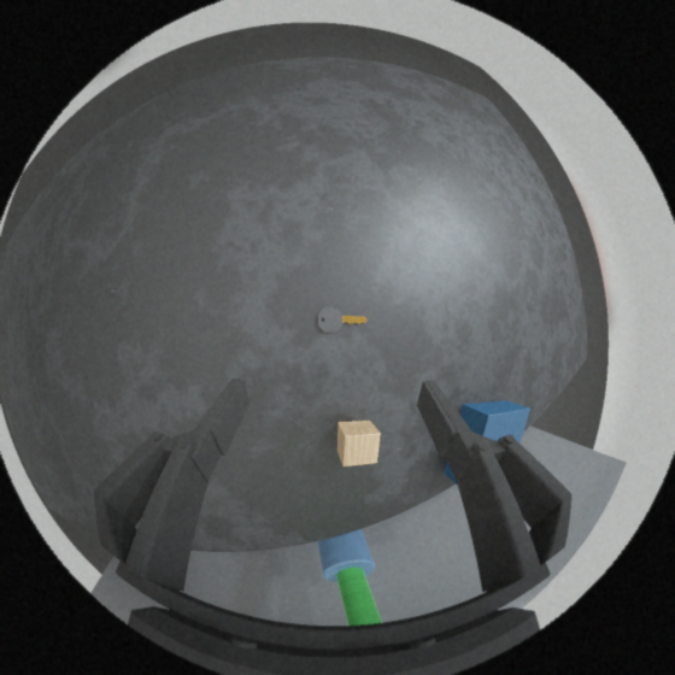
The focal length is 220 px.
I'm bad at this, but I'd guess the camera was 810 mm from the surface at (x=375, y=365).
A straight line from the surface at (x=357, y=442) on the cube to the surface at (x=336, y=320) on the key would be 121 mm long.
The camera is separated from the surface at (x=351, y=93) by 214 mm.
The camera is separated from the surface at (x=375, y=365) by 230 mm.
